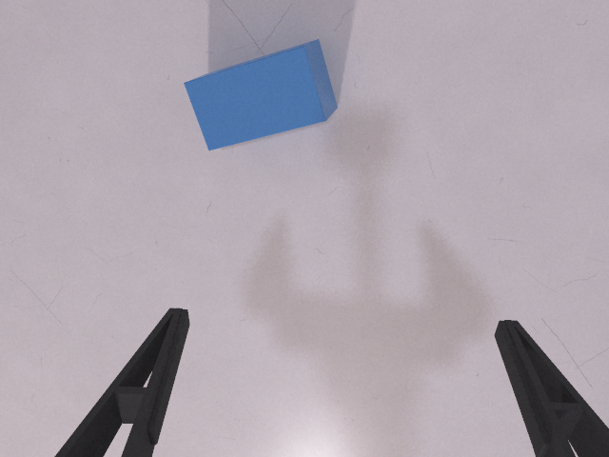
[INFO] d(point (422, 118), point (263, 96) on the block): 0.1 metres.
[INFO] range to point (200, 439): 0.51 metres.
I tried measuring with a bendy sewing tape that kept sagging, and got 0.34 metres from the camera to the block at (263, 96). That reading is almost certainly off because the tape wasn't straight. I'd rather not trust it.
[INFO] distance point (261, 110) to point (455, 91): 0.12 metres.
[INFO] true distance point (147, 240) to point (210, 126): 0.14 metres.
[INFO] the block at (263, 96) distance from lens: 0.32 metres.
